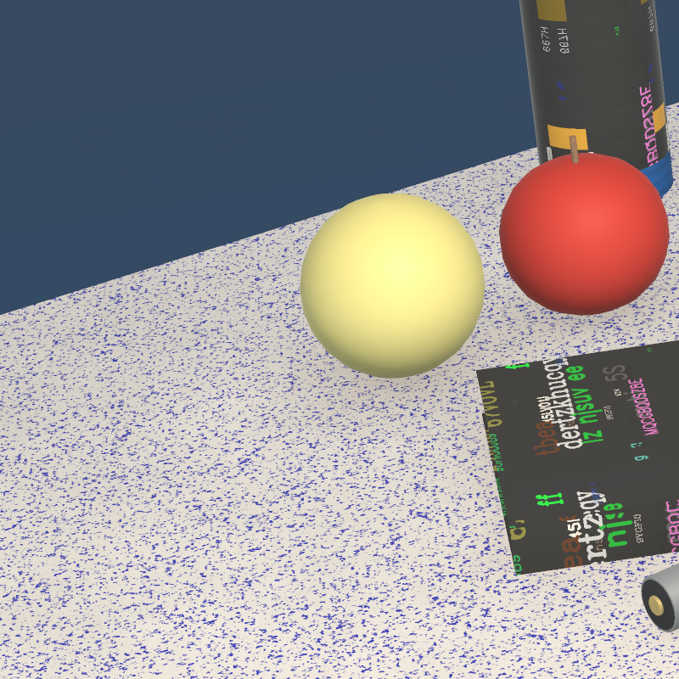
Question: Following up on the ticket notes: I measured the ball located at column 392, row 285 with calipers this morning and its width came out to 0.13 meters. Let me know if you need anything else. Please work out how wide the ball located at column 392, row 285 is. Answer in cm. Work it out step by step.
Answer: Real size: about 13.0 cm (from the question)
There's nothing to calculate: the width is 13.0 cm.
